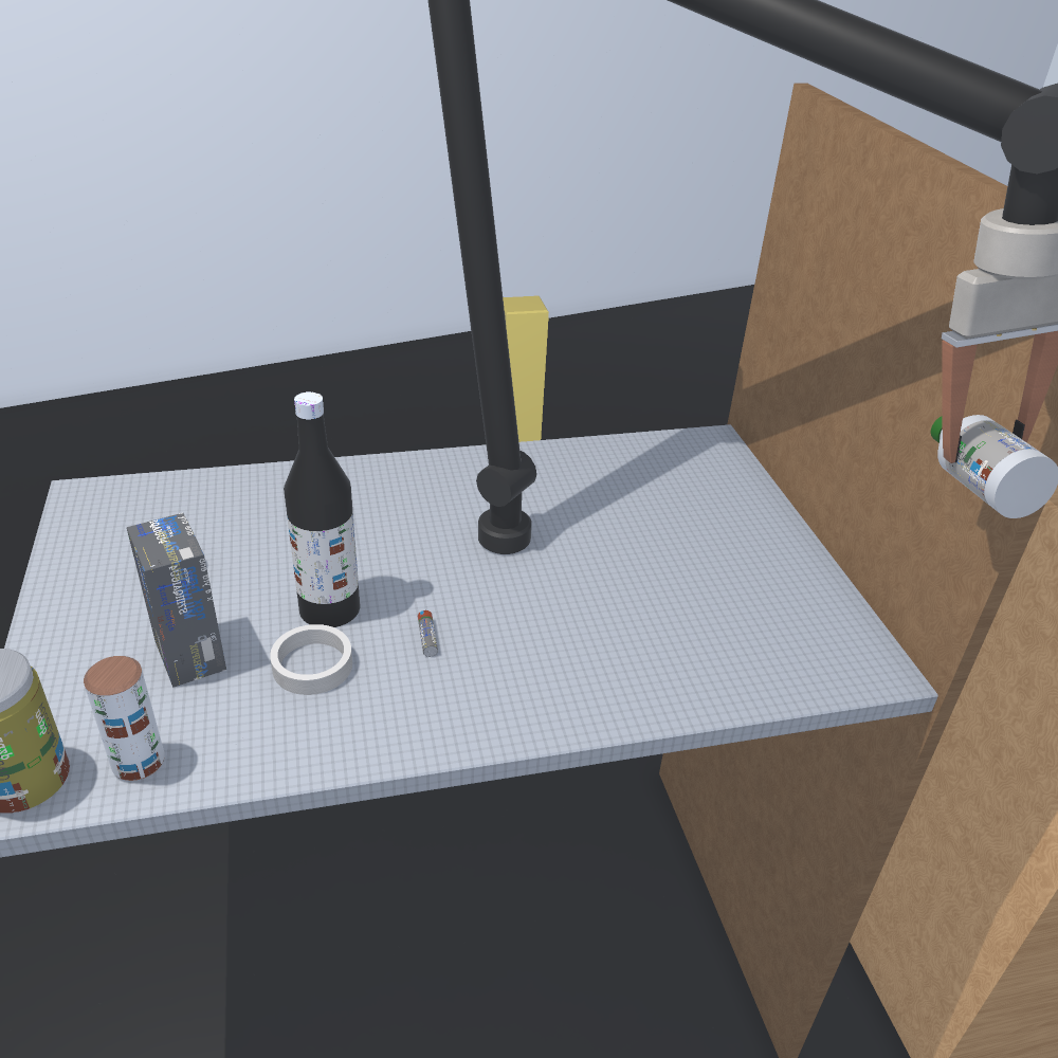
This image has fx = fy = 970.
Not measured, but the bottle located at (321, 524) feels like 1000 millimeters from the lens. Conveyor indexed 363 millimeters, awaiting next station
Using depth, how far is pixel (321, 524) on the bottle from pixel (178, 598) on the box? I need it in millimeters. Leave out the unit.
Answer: 173
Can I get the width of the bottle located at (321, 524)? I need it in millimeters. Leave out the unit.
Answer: 74
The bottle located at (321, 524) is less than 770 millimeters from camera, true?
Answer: no
